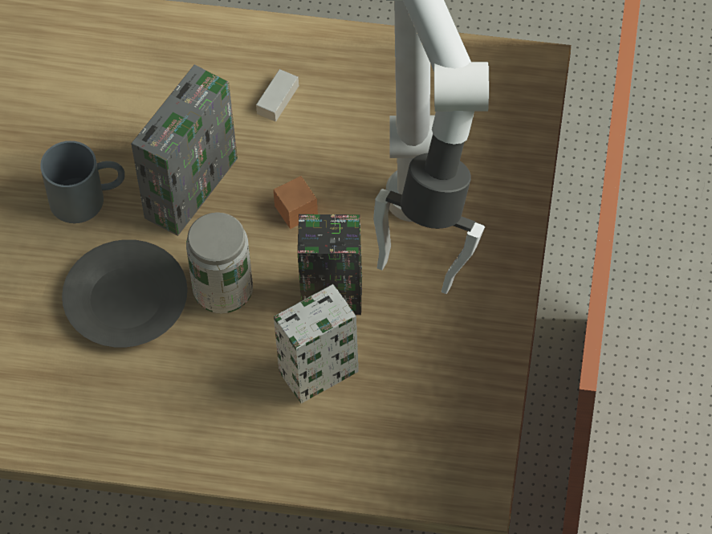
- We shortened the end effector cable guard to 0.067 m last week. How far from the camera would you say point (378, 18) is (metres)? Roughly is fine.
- Approx. 4.8 m
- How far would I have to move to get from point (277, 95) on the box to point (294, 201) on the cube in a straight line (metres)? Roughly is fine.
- Approx. 0.2 m
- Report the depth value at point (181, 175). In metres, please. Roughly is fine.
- Approx. 3.5 m
